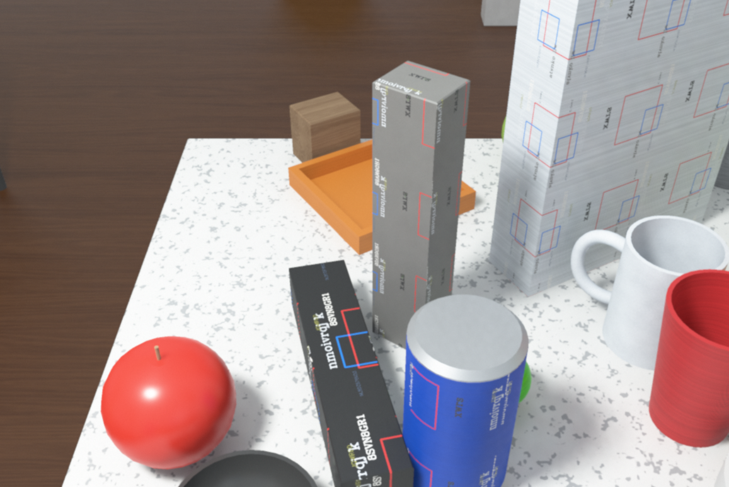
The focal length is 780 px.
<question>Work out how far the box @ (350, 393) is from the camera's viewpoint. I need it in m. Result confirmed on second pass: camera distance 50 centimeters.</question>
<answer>0.5</answer>
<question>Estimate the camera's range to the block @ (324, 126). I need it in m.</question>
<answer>0.745</answer>
